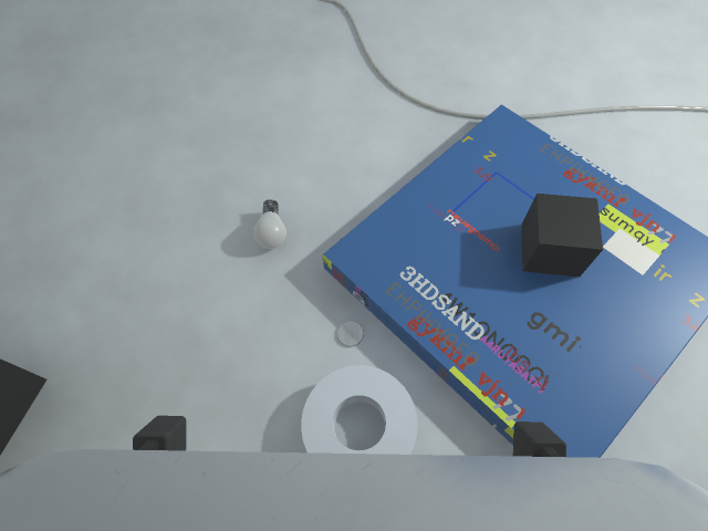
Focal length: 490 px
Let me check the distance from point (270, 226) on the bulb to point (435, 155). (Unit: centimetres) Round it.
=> 15
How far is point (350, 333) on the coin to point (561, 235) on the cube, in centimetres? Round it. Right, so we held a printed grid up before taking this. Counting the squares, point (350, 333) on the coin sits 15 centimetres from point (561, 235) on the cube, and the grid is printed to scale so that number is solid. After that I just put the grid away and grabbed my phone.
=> 15
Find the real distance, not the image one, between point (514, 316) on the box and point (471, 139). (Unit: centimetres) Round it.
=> 15
